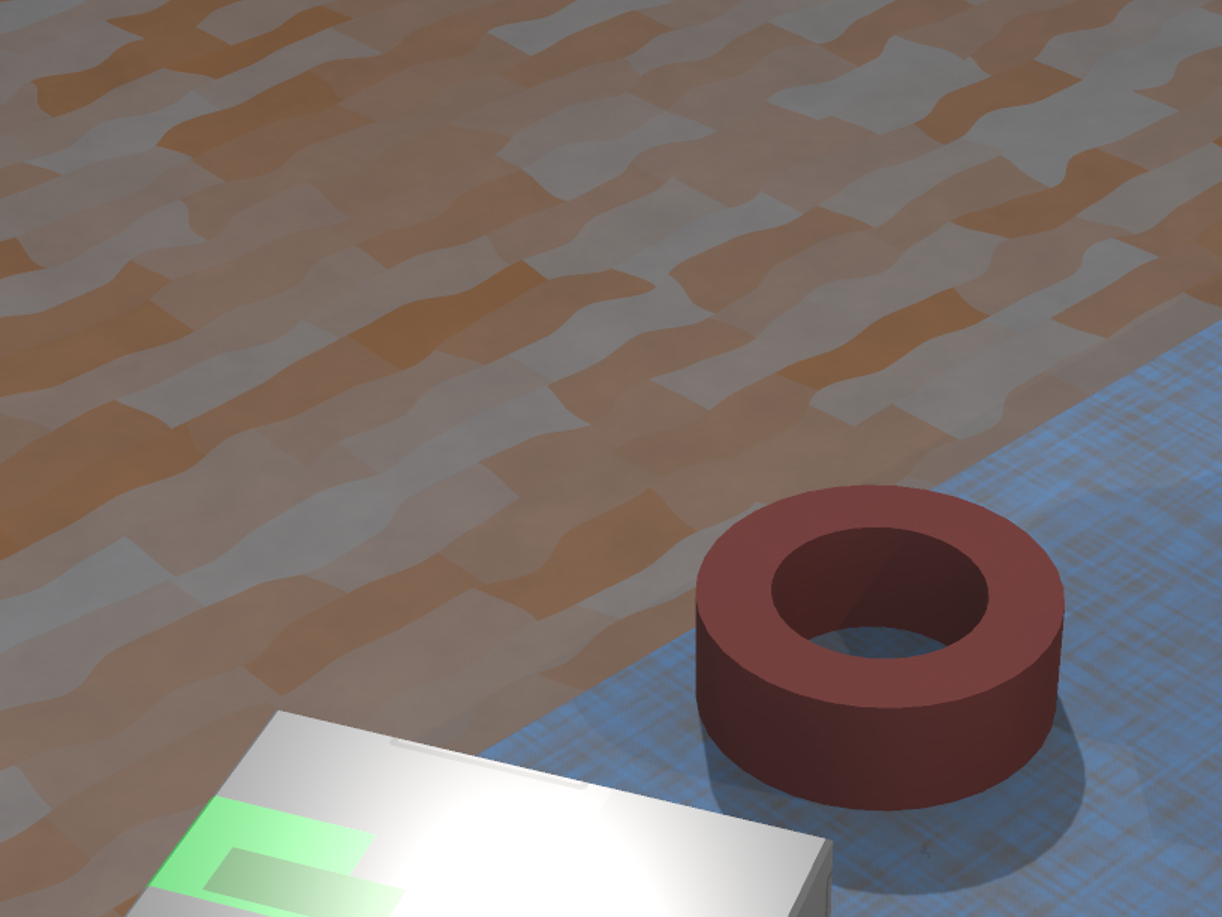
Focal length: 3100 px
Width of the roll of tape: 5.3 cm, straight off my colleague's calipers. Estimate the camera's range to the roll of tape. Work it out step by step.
Actual span = 5.3 cm (given)
Edge pixels: (695, 648), (1061, 648)
Apparent span = 1061 − 695 = 366 px
Depth = focal length × actual span ÷ apparent span = 3100 × 5.3 ÷ 366 = 44.9 cm
